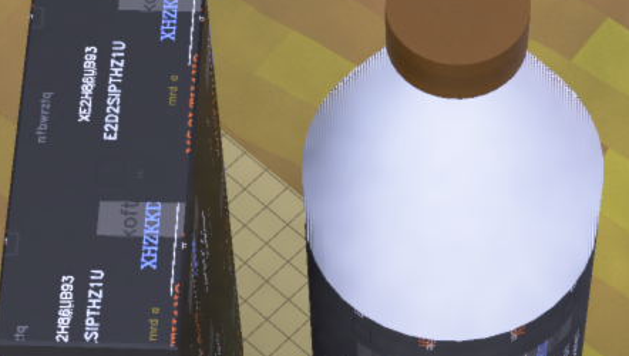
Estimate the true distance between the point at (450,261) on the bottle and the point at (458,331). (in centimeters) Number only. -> 2.5
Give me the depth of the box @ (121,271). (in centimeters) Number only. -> 58
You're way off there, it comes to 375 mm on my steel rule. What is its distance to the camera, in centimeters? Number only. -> 37.5
